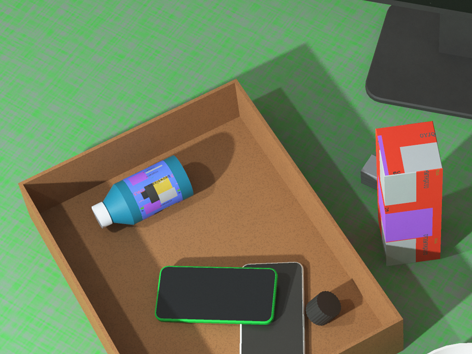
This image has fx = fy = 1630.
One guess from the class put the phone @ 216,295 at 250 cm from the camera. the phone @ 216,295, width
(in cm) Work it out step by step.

Depth ≈ 193.3 cm
Edges: (215, 322), (217, 266)
Apparent size = √((217 - 215)² + (322 - 266)²) = 56 px
Real size = depth × apparent size / focal length = 193.3 × 56 / 1630 = 6.6 cm
